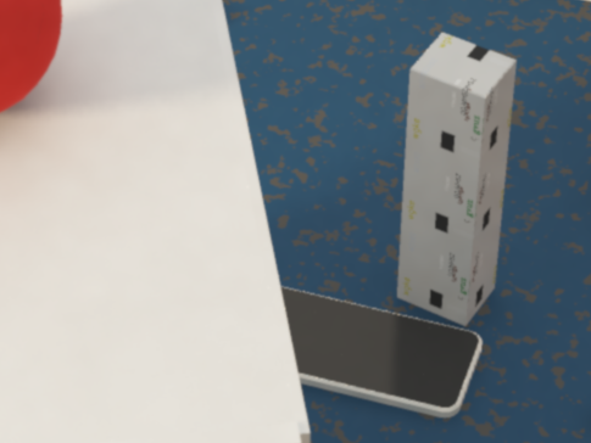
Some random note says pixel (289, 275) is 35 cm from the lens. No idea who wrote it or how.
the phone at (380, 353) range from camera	149.4 cm
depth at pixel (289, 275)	155.3 cm
